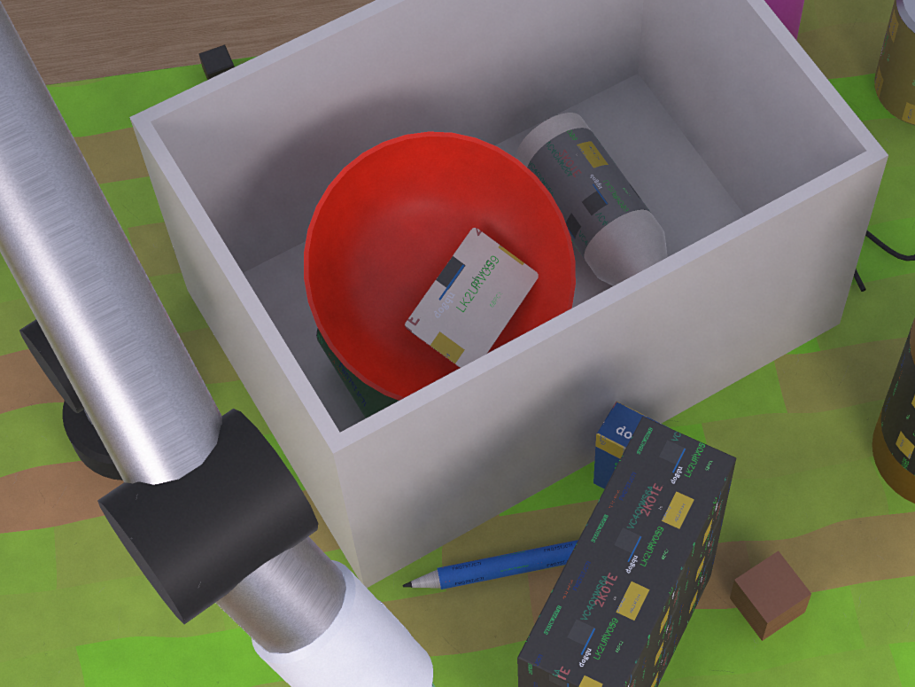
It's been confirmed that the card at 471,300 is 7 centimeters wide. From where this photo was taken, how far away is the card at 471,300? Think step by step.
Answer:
Real size ≈ 7.0 cm (your figure)
Endpoints: (438, 276), (505, 324)
Size in pixels = √((505 − 438)² + (324 − 276)²) = 82 px
Focal length ≈ 1980 px
Depth = focal length × real size ÷ size in pixels = 1980 × 7.0 ÷ 82 = 169.0 cm
